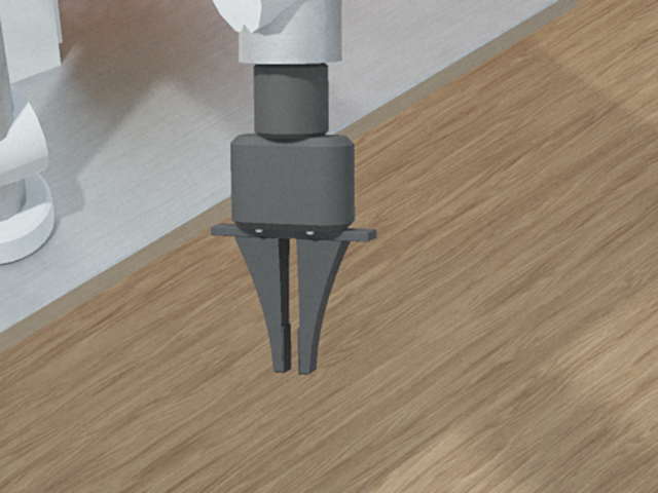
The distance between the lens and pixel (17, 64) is 1820 millimeters.
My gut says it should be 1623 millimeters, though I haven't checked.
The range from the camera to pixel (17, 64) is 1820 millimeters.
